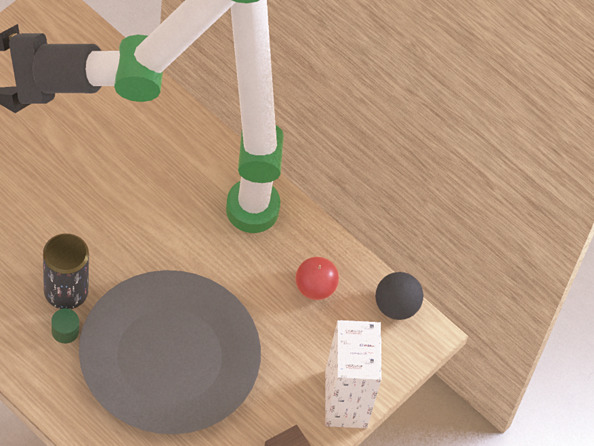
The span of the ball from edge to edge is 0.07 meters.
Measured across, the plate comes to 0.26 meters.
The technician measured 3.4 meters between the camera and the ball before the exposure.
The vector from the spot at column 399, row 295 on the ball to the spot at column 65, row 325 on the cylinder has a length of 0.52 meters.
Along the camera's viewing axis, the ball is 3.4 meters out.
